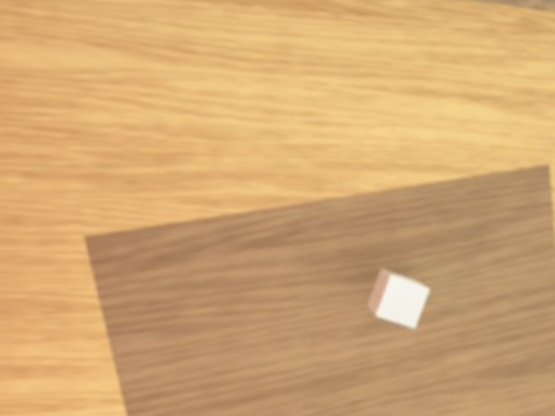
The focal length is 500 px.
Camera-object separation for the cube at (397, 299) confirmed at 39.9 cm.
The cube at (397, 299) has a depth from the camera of 39.9 cm.
